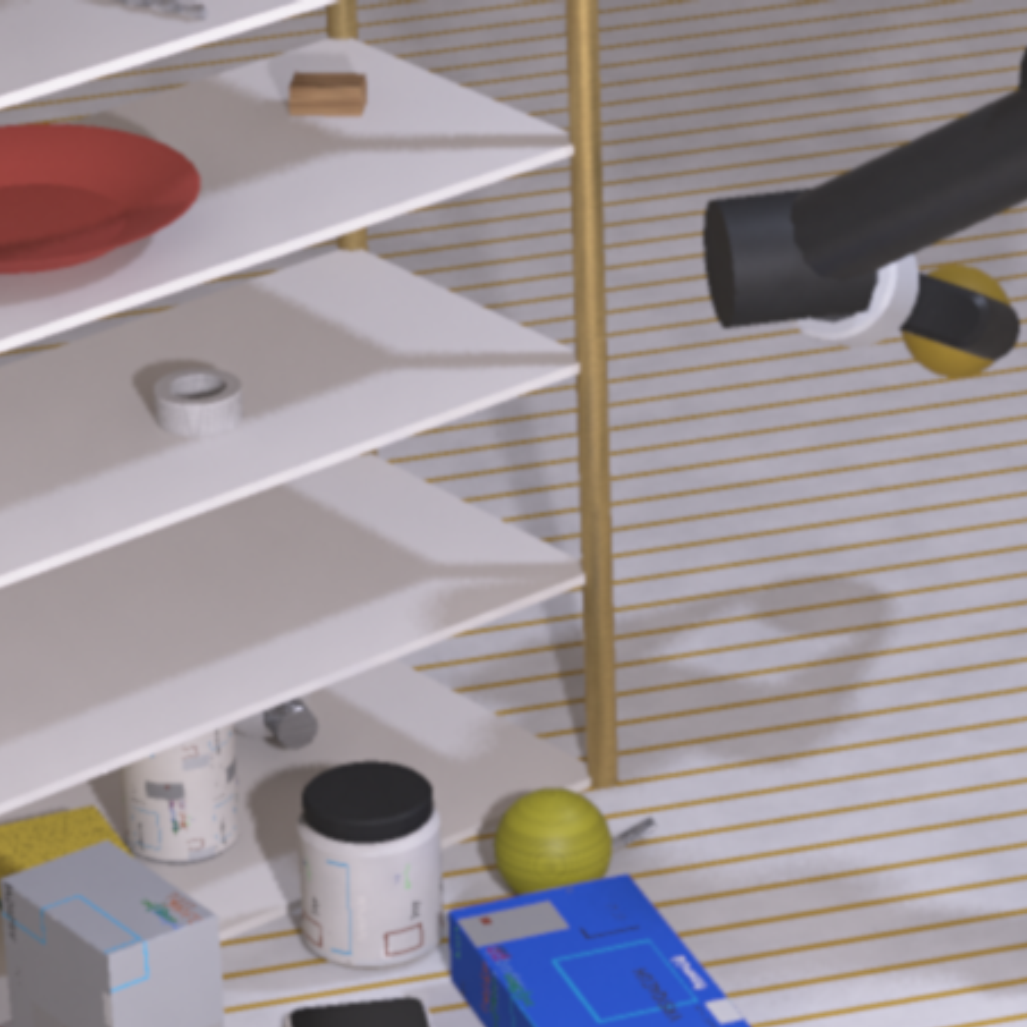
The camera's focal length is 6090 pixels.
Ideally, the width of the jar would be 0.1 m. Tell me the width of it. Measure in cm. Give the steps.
Distance from the camera ≈ 334.2 cm
Endpoints: (299, 868), (442, 862)
Size in pixels = sqrt((442 - 299)^2 + (868 - 862)^2) = 143 px
Physical size = distance from the camera * size in pixels / focal length = 334.2 * 143 / 6090 = 7.8 cm
